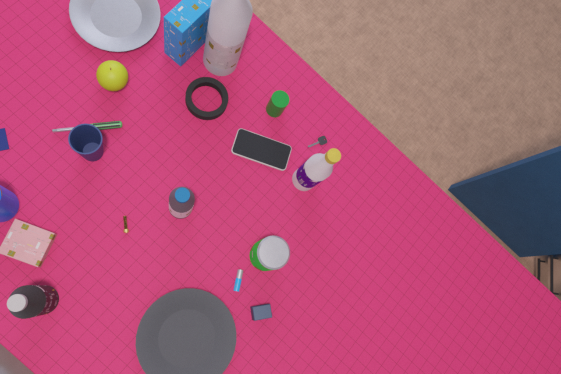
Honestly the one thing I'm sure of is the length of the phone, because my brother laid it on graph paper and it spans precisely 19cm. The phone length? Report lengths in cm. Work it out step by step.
Real span ≈ 19.0 cm (given)
No estimate is needed, so the answer is 19.0 cm.
